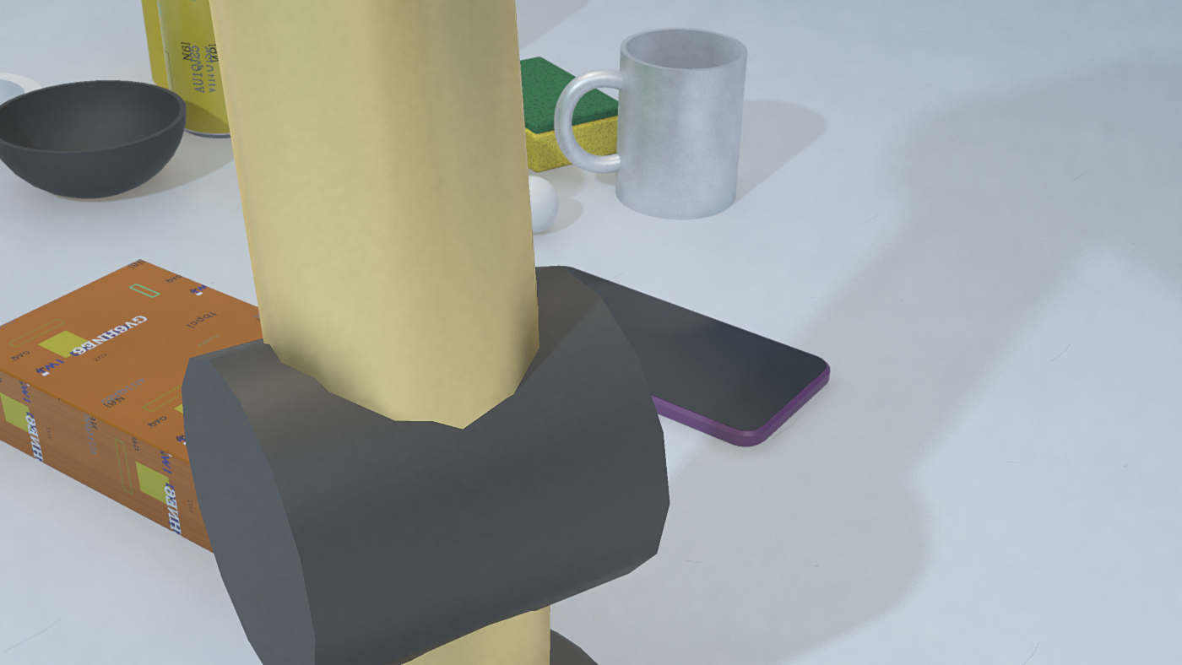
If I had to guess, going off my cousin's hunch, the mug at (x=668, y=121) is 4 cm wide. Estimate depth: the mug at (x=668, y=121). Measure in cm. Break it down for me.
Physical span ≈ 10.1 cm
Opposite edges: (555, 113), (740, 128)
Span in pixels = √((740 - 555)² + (128 - 113)²) = 186 px
Focal length ≈ 1420 px
Depth = focal length × physical span / span in pixels = 1420 × 10.1 / 186 = 77.1 cm
